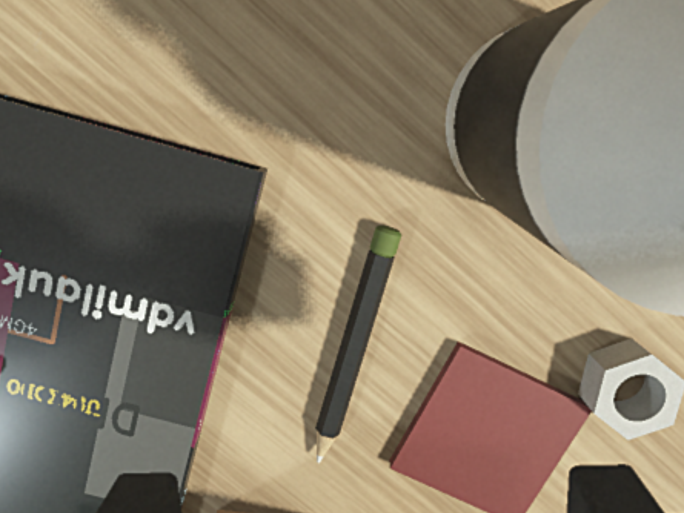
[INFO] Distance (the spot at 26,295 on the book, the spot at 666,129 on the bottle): 180 mm
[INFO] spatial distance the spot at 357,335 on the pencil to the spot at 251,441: 57 mm
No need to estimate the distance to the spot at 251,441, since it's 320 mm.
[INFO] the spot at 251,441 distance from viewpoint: 320 mm
